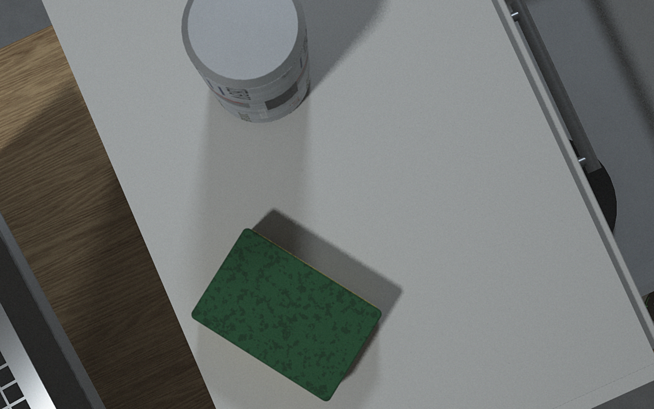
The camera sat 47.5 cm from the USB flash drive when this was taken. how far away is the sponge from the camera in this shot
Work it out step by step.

Real size: about 9.9 cm
Endpoints: (217, 271), (355, 357)
Size in pixels = sqrt((355 - 217)^2 + (357 - 271)^2) = 163 px
Focal length: about 870 px
Distance from the camera = focal length * real size / size in pixels = 870 * 9.9 / 163 = 52.8 cm
